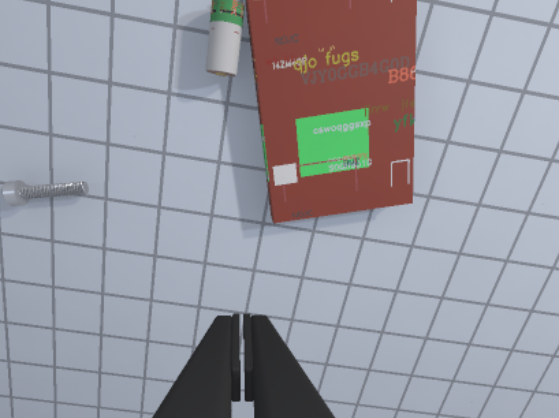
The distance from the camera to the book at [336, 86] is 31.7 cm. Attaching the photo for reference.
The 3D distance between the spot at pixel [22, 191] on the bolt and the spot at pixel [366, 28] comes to 32.3 cm.
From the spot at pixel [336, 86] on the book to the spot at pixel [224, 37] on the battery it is 9.7 cm.
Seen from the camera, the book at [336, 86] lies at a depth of 31.7 cm.
